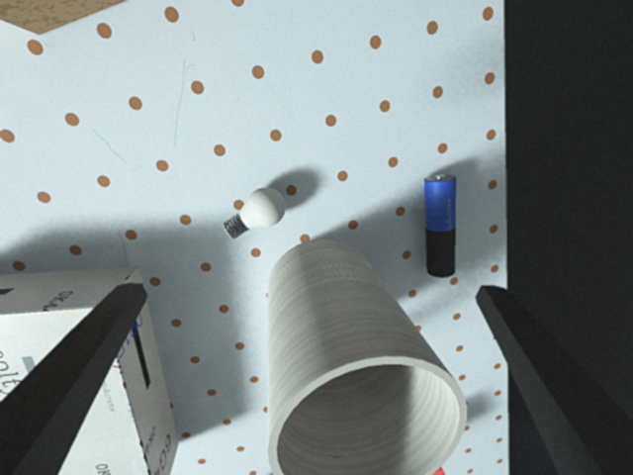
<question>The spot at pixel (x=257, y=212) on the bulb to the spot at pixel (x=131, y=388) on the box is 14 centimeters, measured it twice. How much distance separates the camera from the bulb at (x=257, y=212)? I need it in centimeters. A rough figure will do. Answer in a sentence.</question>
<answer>That's 19 centimeters.</answer>
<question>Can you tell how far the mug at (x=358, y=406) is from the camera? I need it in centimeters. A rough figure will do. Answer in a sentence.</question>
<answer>That's 19 centimeters.</answer>
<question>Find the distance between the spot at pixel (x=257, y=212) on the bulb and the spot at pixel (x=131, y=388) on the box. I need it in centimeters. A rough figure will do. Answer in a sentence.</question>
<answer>It's 14 centimeters, as stated.</answer>
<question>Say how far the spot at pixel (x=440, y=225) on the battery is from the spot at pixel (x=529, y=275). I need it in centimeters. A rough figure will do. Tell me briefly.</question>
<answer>Straight line: 169 centimeters.</answer>
